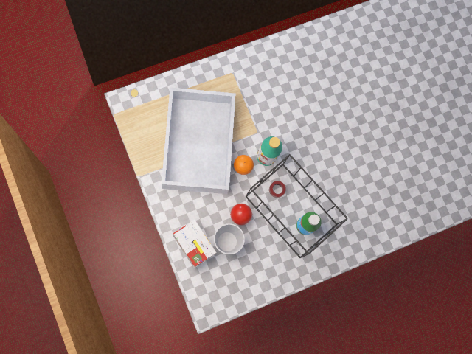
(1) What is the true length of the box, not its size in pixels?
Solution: 0.12m
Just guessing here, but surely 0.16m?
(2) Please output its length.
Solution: 0.12m
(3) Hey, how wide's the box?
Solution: 0.08m
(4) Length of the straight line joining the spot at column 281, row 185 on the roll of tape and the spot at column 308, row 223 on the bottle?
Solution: 0.17m
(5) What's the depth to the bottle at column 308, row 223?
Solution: 1.93m
